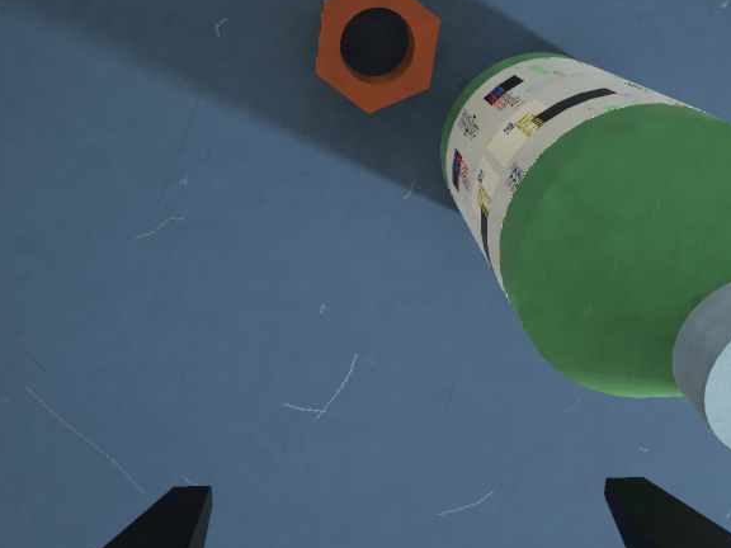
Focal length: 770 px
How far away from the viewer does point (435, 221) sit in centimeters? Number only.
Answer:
30
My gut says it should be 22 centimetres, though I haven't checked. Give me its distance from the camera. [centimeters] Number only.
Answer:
30
